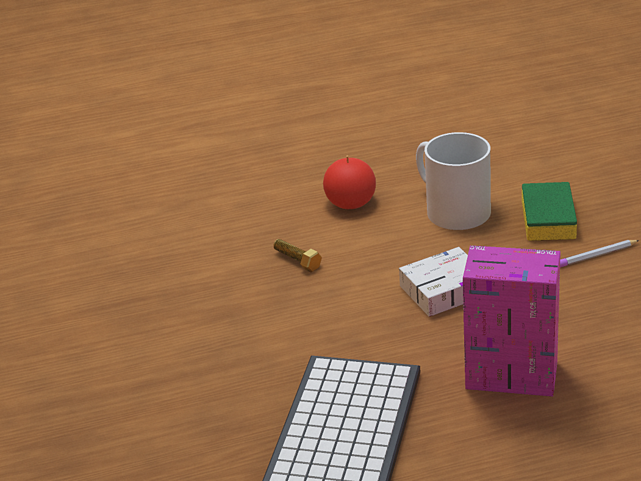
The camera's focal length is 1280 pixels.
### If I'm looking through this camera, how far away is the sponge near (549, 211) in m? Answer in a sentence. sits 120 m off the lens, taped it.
120 m can't be right. It looks like about 1.68 m.

